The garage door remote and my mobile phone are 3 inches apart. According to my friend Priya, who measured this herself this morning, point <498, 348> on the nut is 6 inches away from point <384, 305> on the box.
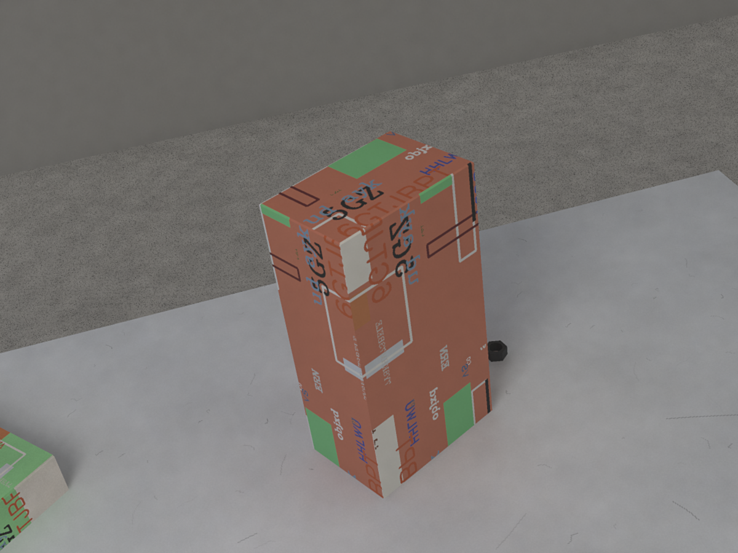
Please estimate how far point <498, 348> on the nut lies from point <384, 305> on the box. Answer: 6 inches
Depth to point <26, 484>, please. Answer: 20 inches
